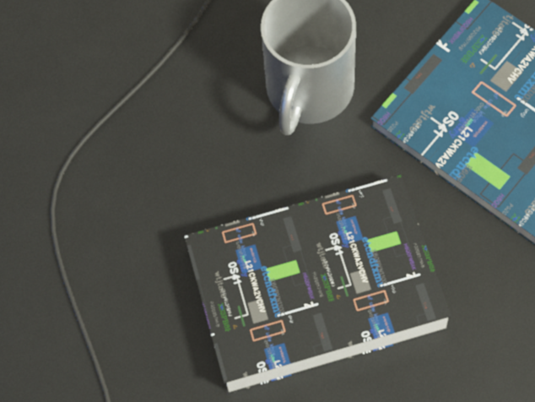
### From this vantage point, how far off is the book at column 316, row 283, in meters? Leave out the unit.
1.23

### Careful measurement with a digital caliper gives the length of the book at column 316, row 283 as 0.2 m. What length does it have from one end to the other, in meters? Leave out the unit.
0.2

